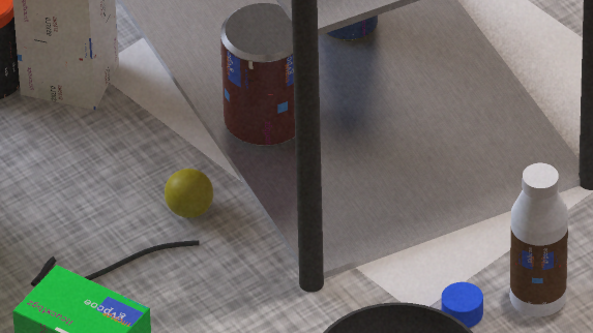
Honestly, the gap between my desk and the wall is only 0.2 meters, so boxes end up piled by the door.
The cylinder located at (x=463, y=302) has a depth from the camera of 4.2 meters.
